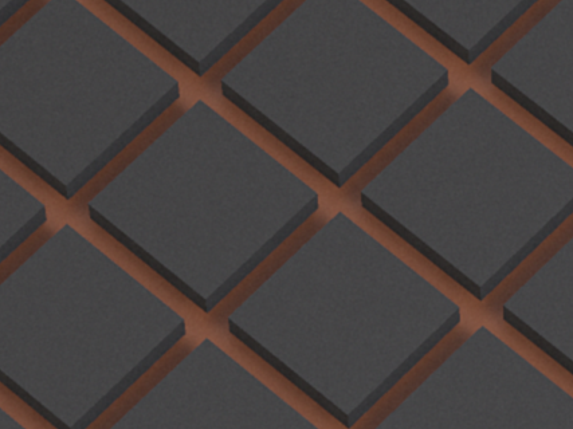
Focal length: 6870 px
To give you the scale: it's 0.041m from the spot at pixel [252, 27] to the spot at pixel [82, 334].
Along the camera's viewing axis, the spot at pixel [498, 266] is 0.693m out.
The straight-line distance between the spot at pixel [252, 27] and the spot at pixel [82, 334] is 0.041m.
